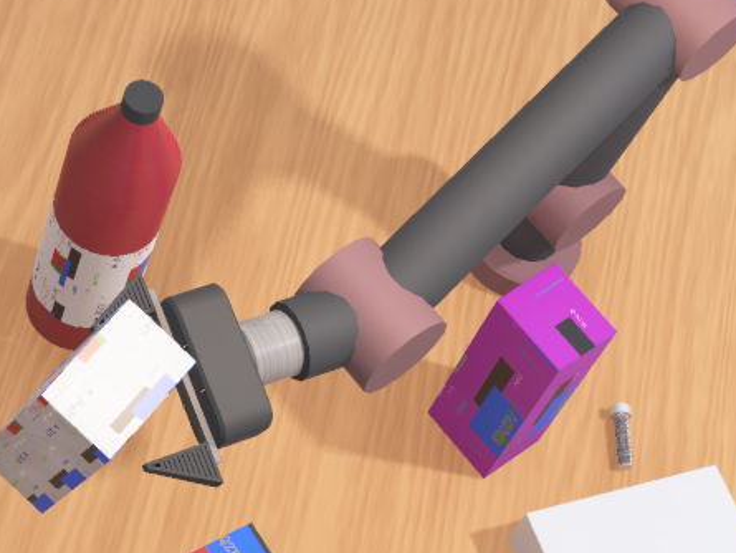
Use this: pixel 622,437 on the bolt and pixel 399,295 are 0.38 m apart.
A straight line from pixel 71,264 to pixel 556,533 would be 0.45 m long.
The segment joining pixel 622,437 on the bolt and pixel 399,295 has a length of 0.38 m.
